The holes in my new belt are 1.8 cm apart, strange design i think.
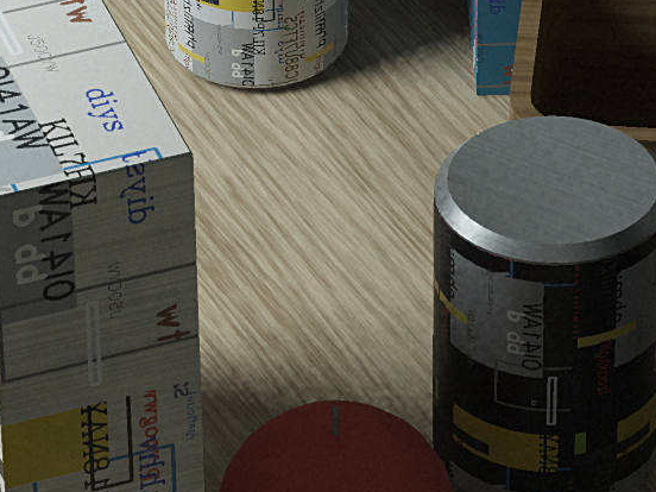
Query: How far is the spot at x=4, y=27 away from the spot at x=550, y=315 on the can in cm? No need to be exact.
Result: approximately 20 cm
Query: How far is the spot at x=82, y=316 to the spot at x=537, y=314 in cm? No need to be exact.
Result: approximately 17 cm
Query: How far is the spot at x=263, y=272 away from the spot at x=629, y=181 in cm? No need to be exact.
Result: approximately 19 cm
